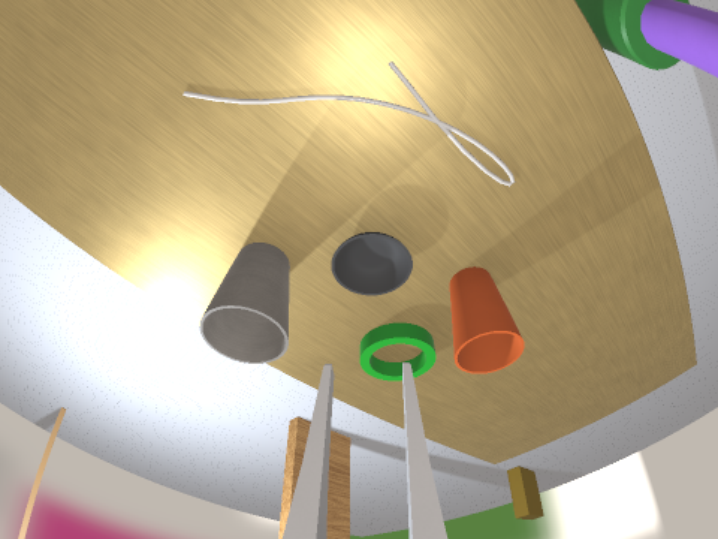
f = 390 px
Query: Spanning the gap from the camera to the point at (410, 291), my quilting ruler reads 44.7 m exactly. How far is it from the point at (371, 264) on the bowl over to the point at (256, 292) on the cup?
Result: It comes to 13.4 cm.
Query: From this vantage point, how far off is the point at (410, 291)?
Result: 44.7 m can't be right. It looks like about 44.7 cm.
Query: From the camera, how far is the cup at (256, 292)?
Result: Somewhere near 33.5 cm.
